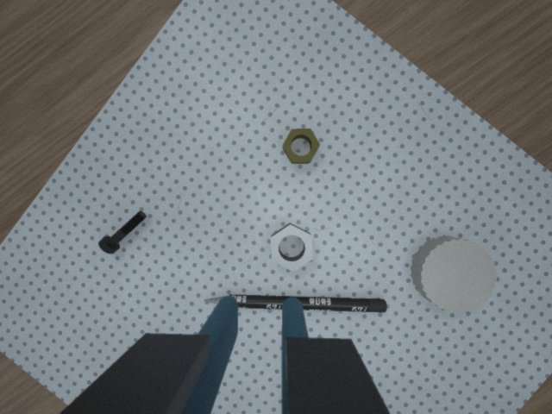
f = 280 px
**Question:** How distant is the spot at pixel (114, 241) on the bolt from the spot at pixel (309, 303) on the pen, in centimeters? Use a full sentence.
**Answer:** The straight-line distance between the spot at pixel (309, 303) on the pen and the spot at pixel (114, 241) on the bolt is 16.5 cm.

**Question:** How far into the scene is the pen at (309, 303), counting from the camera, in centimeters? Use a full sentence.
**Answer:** The depth of the pen at (309, 303) is 22.4 cm.

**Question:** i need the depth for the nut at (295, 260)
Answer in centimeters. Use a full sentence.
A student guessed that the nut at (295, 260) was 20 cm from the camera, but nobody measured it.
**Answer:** The range from the camera to the nut at (295, 260) is 22 cm.

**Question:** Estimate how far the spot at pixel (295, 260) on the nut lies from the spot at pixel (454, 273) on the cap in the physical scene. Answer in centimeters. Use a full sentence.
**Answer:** Measured in 3D, the distance from the spot at pixel (454, 273) on the cap to the spot at pixel (295, 260) on the nut is 12.1 cm.

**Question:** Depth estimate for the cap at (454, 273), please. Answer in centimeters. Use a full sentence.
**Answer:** Along the camera's viewing axis, the cap at (454, 273) is 21.3 cm out.

